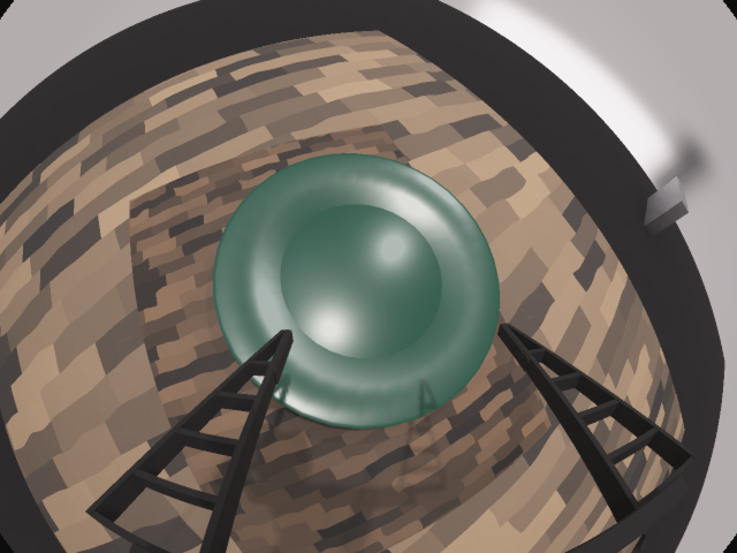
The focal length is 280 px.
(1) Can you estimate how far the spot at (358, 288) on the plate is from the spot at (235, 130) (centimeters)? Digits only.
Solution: 23
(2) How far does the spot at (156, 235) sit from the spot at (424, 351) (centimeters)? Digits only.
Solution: 25.6
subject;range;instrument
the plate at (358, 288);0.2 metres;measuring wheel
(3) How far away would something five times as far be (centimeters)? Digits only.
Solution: 100
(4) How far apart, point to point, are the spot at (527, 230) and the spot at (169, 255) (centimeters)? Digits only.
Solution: 34.1
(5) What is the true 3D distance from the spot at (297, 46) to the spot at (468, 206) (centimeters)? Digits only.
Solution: 36.9
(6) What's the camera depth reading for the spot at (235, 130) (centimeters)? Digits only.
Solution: 23.9
